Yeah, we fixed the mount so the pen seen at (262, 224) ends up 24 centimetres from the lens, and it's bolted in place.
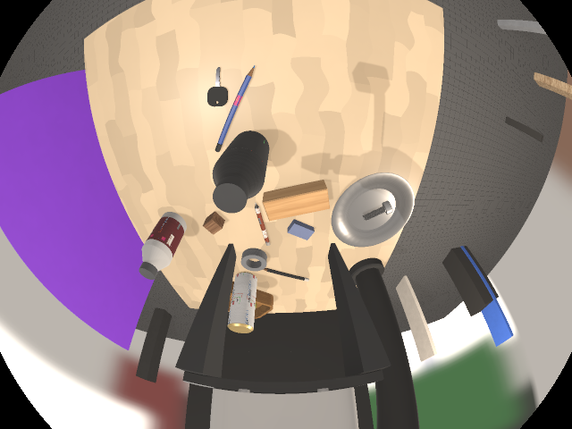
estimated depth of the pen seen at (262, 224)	24 centimetres
